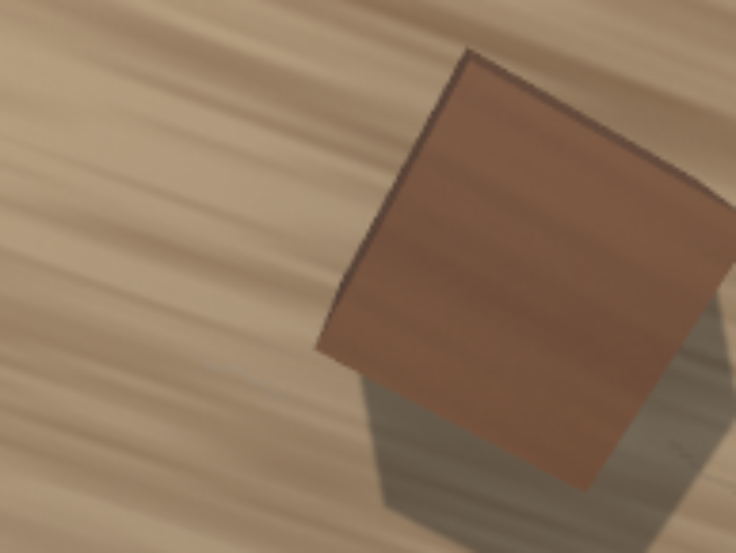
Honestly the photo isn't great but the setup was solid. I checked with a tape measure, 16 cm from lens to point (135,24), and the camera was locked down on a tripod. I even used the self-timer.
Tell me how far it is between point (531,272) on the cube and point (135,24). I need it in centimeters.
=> 6.4 cm
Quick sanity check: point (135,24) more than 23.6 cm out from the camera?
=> no
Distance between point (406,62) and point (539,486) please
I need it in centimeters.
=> 6 cm
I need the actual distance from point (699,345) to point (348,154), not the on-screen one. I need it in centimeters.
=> I get 5.3 cm.
